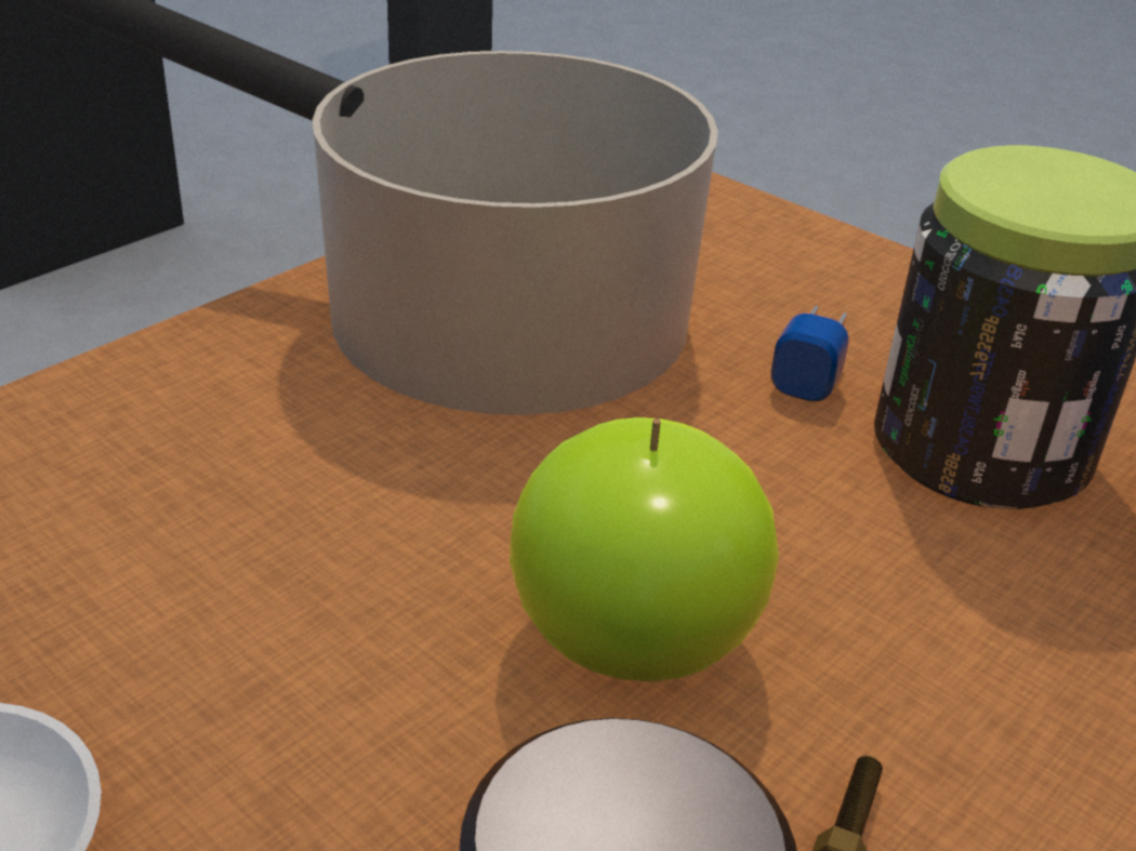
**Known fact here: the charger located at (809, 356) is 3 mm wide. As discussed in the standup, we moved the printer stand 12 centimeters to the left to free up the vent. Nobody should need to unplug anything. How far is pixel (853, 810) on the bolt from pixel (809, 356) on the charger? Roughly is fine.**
22 centimeters

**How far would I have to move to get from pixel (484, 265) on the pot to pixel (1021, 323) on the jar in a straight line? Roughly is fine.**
19 centimeters

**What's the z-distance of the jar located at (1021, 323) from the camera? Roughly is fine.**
44 centimeters

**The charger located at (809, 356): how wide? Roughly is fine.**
That 3 mm doesn't fit this picture. I'd estimate 3 centimeters.

